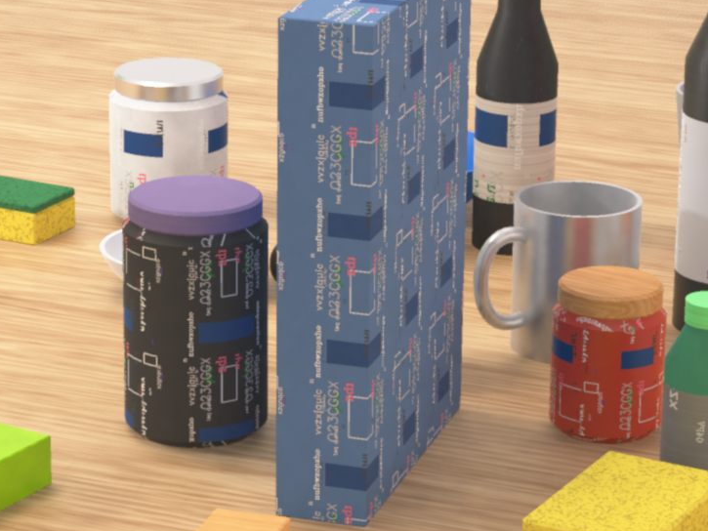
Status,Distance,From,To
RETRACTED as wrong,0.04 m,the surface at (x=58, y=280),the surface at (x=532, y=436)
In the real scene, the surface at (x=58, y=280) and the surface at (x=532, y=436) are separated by 0.43 m, point to point.
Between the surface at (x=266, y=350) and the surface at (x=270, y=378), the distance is 0.11 m.
